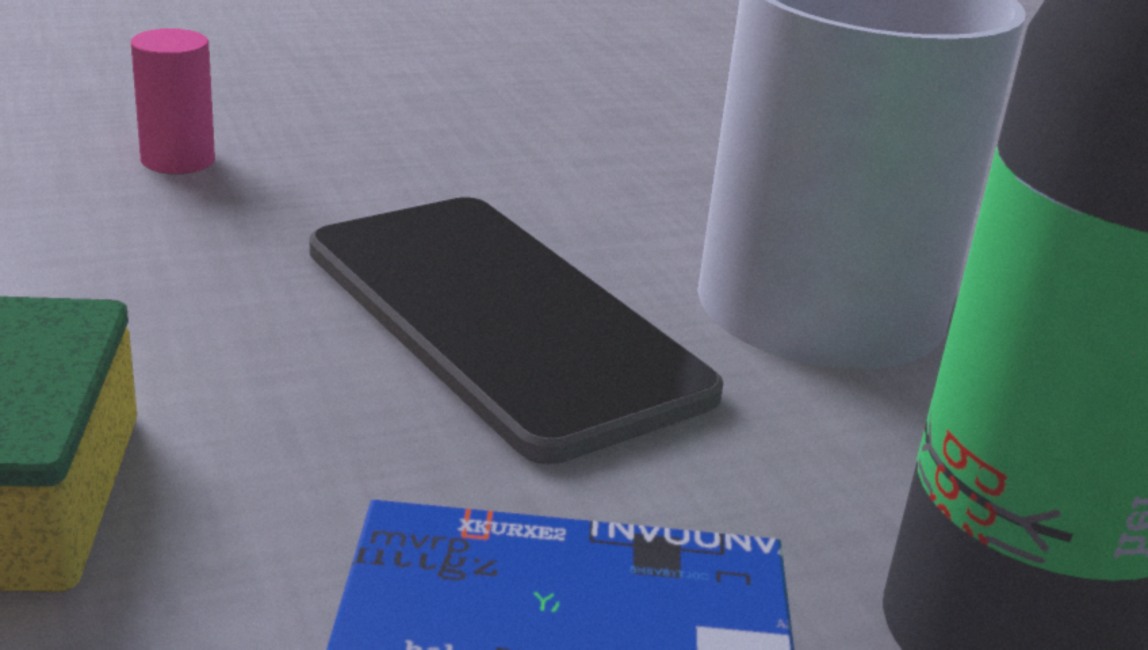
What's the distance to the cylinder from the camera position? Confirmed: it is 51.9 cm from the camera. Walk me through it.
Depth ≈ 51.9 cm, as given
Answer: 51.9 cm
